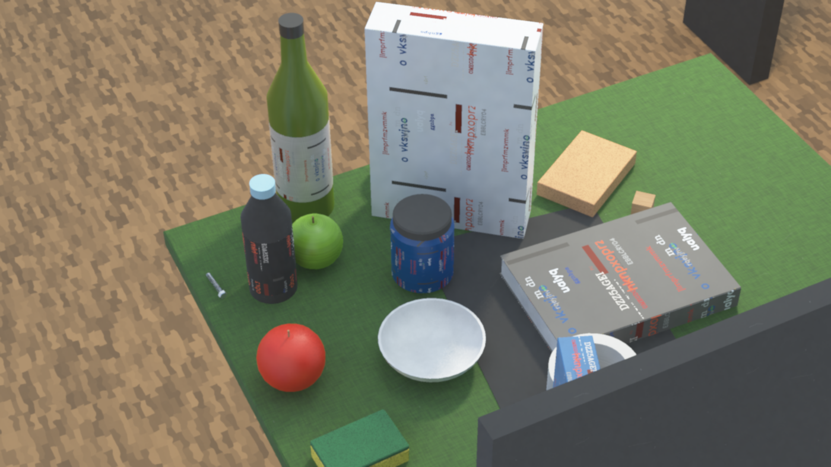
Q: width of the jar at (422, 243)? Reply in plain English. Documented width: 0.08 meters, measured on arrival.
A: 0.08 meters
